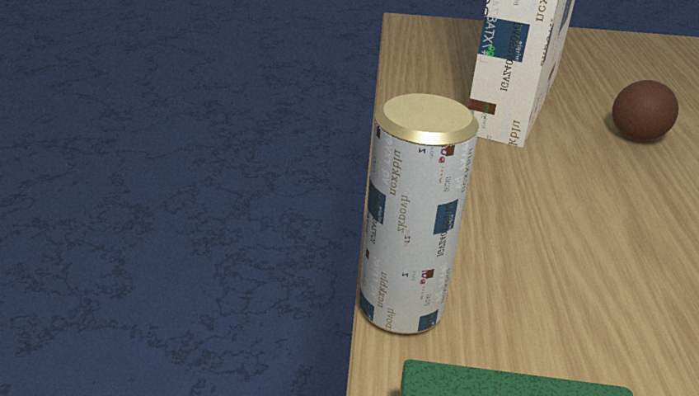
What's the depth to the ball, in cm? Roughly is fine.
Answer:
57 cm
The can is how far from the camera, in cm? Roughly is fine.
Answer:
32 cm
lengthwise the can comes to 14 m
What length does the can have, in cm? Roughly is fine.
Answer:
14 m can't be right. It looks like about 14 cm.
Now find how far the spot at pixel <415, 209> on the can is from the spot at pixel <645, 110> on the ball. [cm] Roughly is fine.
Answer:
35 cm
